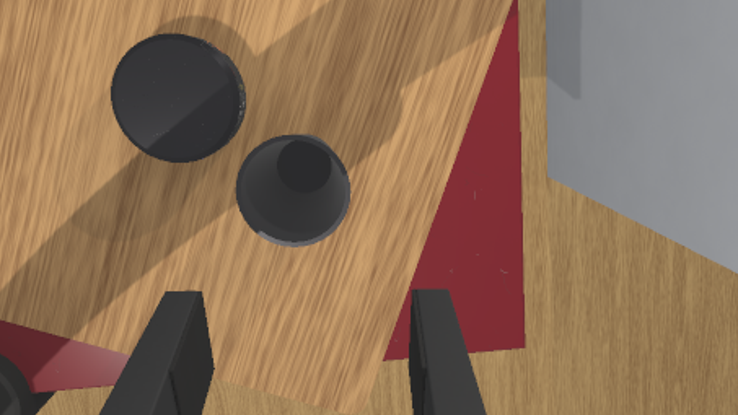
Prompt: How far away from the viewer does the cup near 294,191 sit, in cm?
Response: 46.1 cm.

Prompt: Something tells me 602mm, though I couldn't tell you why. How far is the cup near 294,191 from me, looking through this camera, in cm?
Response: 46.1 cm.

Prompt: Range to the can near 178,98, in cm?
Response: 41.5 cm.

